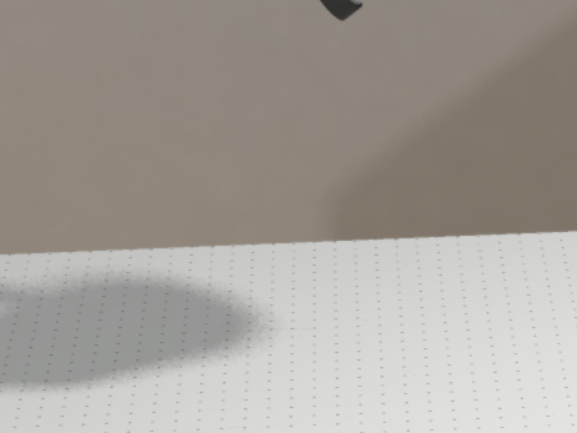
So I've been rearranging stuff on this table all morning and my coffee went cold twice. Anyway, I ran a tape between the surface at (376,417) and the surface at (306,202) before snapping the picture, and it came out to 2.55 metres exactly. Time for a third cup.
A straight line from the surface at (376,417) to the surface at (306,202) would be 2.55 metres long.
